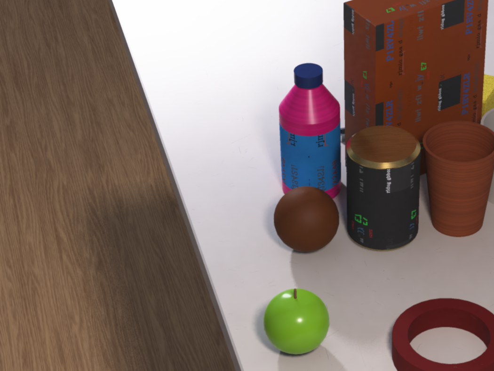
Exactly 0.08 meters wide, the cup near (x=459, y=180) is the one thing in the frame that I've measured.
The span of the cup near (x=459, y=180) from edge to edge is 0.08 meters.
